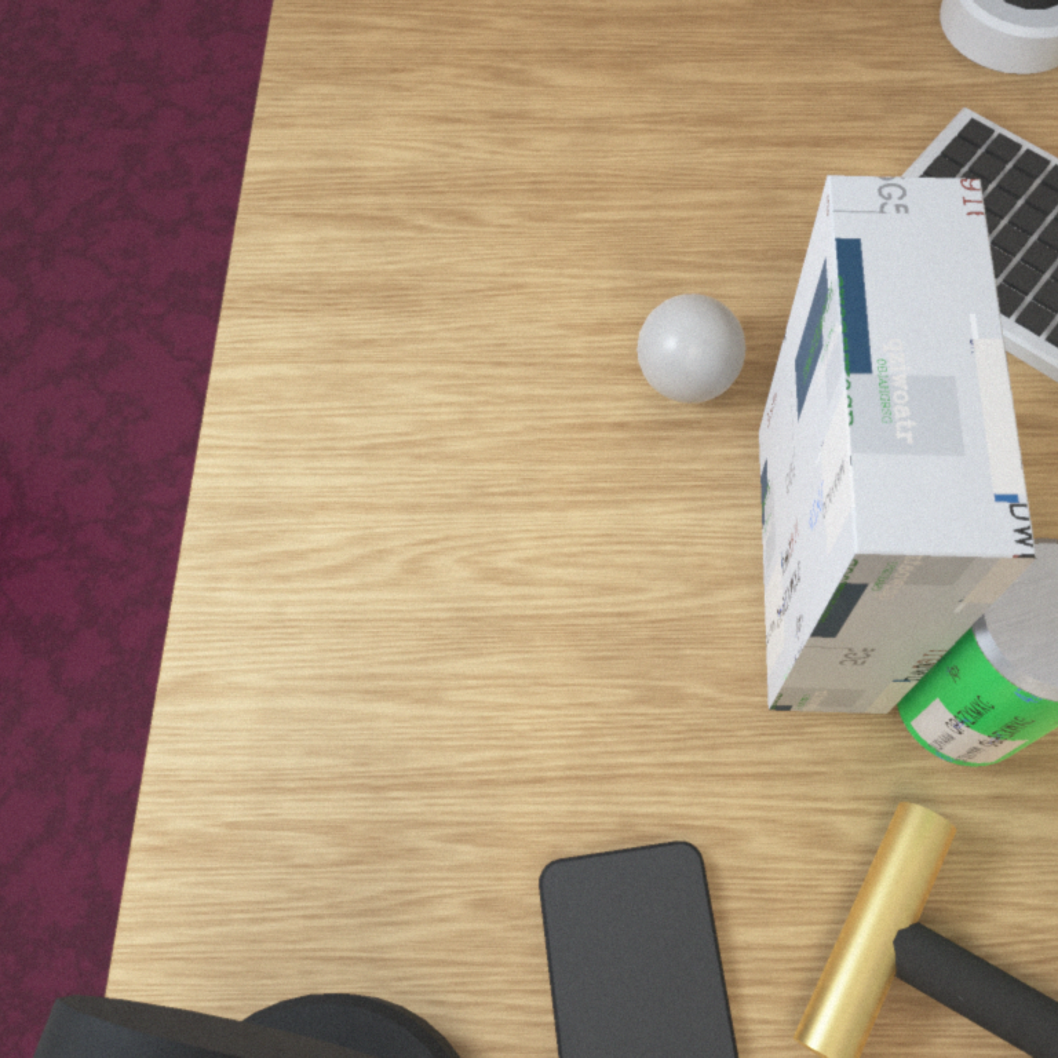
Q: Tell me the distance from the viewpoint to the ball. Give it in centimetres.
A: Approx. 53 centimeters
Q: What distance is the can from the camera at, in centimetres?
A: Approx. 39.1 centimeters
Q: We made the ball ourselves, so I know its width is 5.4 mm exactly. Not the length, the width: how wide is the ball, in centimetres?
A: It looks closer to 5.4 centimeters, so I'd double-check that 5.4 mm.
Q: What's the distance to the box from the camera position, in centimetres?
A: Approx. 34.6 centimeters
